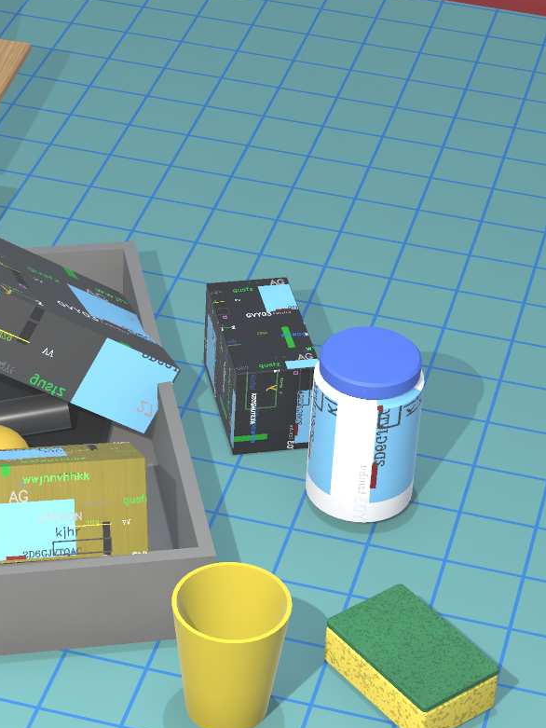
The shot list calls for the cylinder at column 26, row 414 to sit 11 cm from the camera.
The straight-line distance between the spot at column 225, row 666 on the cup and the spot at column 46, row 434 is 33 cm.
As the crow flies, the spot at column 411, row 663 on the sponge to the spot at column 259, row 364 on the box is 30 cm.
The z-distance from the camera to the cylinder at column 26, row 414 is 172 cm.
